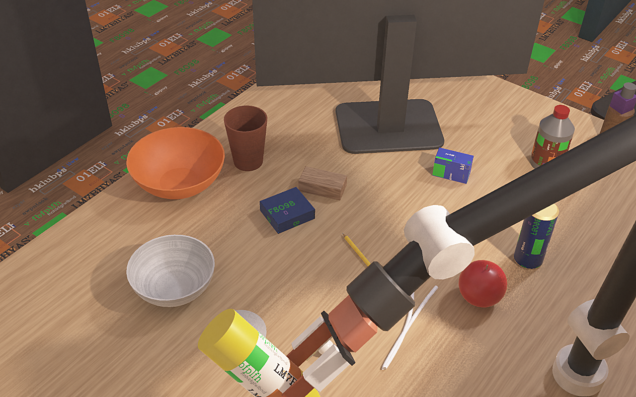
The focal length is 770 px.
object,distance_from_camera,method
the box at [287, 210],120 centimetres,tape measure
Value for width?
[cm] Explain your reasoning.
Distance = 120.0 cm (as stated)
Edge pixels: (266, 218), (308, 201)
Span in the image = sqrt((308 - 266)^2 + (218 - 201)^2) = 45 px
Real span = distance * span in the image / focal length = 120.0 * 45 / 770 = 7.0 cm
